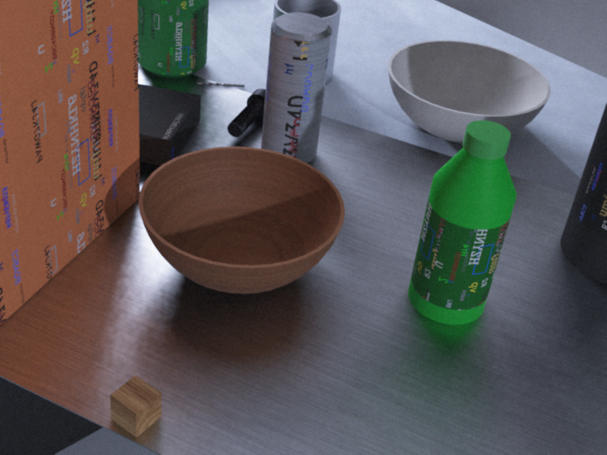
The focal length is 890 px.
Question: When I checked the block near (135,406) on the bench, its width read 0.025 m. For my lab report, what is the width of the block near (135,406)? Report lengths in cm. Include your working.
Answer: Physical span = 2.5 cm, as given
Answer: 2.5 cm
